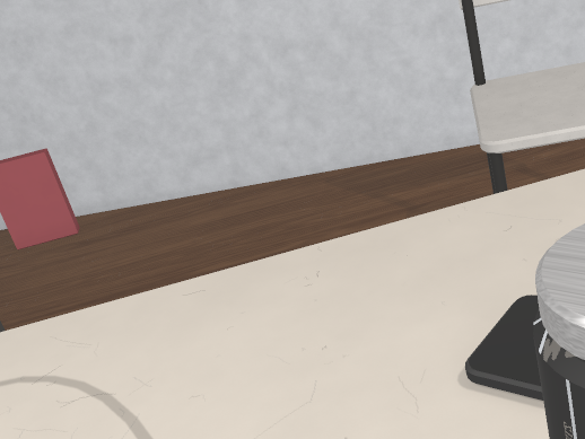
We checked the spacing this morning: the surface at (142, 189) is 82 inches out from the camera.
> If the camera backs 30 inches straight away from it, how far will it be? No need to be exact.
112 inches
